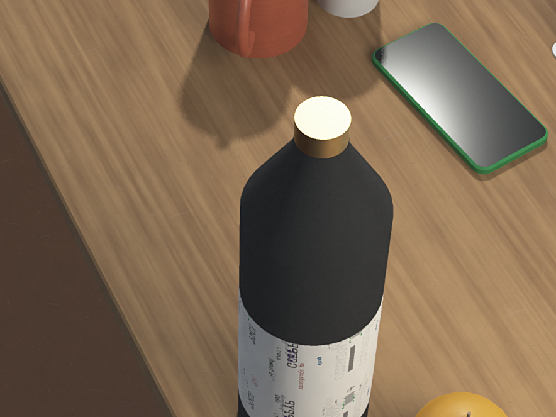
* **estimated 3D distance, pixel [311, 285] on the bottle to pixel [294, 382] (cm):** 11
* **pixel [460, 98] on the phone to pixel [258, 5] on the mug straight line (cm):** 17
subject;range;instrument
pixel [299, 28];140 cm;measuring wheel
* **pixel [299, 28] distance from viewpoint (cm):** 140
